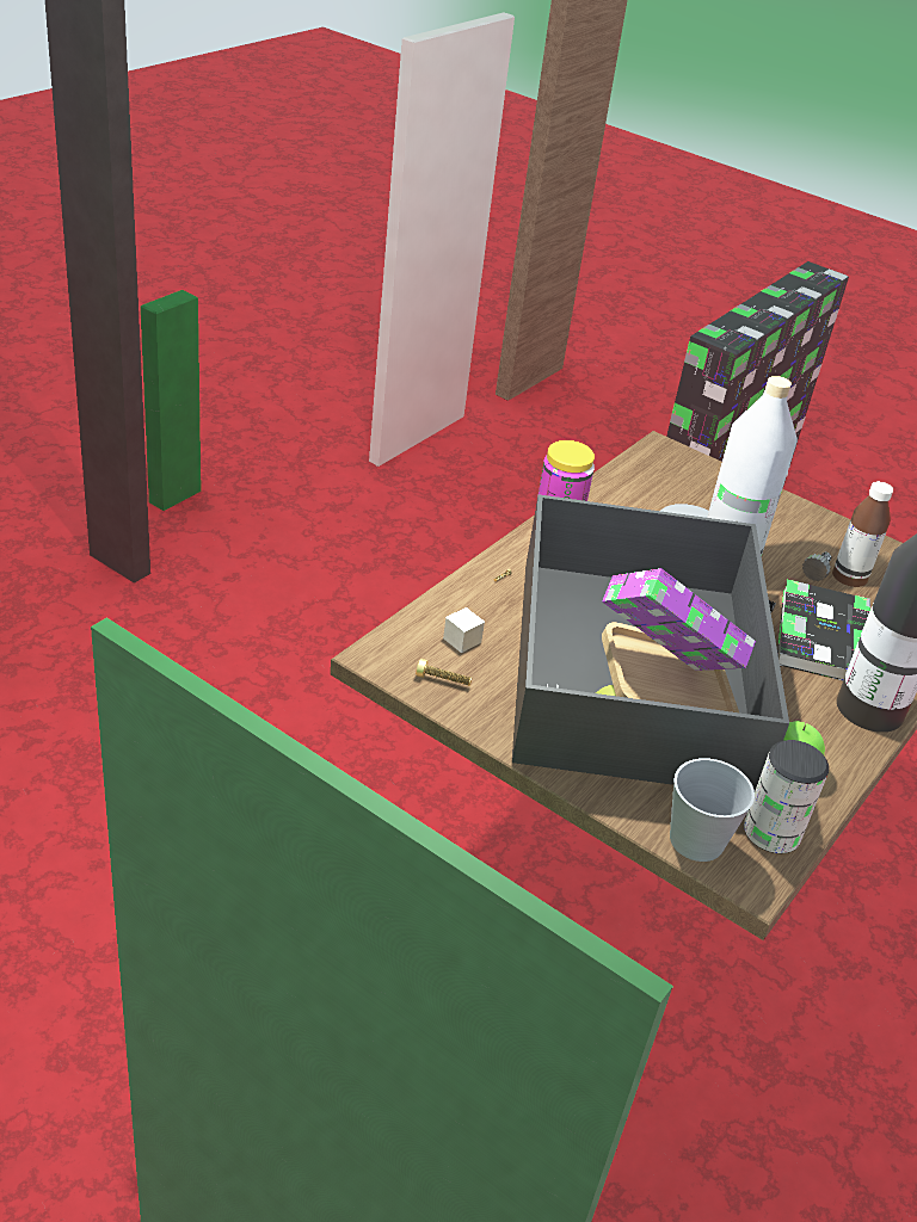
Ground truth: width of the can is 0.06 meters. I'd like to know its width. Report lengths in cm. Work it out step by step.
Physical size = 6.0 cm (as stated)
There's nothing to calculate: the width is 6.0 cm.
